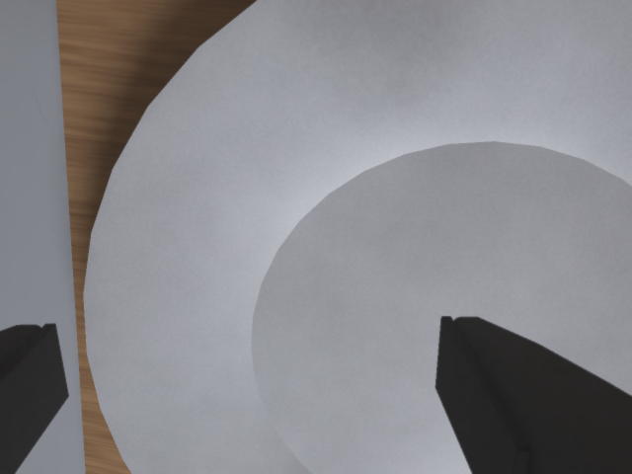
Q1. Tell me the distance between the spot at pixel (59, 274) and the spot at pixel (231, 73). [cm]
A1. About 9.6cm.

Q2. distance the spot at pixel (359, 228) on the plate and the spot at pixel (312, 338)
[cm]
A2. About 4cm.

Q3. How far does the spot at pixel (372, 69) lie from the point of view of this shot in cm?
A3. About 13cm.

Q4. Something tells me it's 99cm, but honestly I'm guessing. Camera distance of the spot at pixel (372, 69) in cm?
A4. About 13cm.

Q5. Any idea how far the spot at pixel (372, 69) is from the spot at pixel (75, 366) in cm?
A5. About 14.8cm.

